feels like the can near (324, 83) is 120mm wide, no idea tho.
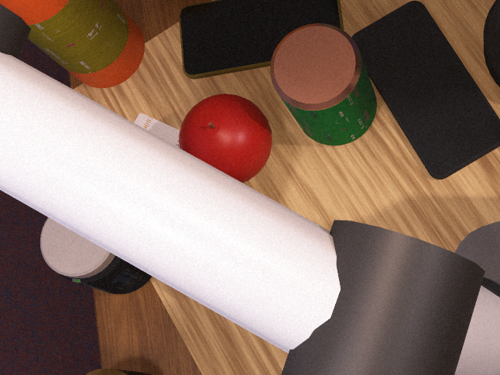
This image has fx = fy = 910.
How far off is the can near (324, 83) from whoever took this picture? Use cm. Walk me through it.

Physical size ≈ 7.0 cm
Opposite edges: (289, 109), (362, 59)
Apparent size = sqrt((362 - 289)^2 + (109 - 59)^2) = 88 px
Distance from the camera = focal length * physical size / apparent size = 910 * 7.0 / 88 = 72.4 cm
